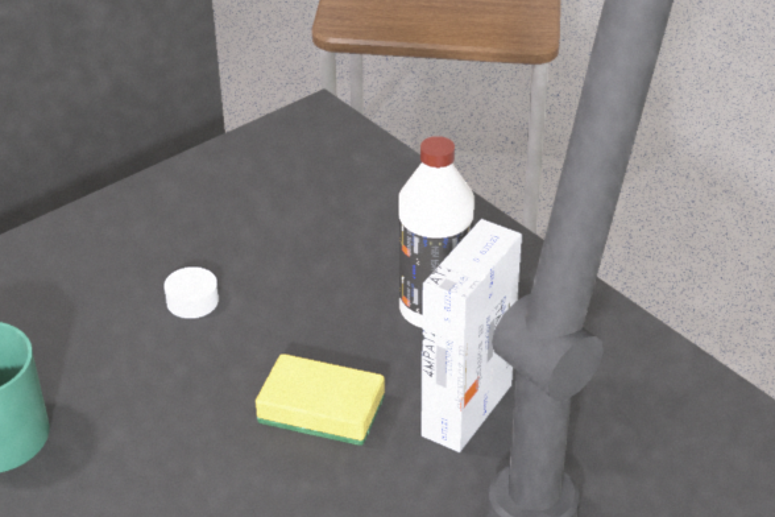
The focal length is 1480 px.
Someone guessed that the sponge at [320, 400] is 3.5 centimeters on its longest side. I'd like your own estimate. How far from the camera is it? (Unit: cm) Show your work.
True size ≈ 10.1 cm
Edge pixels: (264, 386), (377, 412)
Size in pixels = √((377 − 264)² + (412 − 386)²) = 116 px
Depth = focal length × true size ÷ size in pixels = 1480 × 10.1 ÷ 116 = 128.9 cm
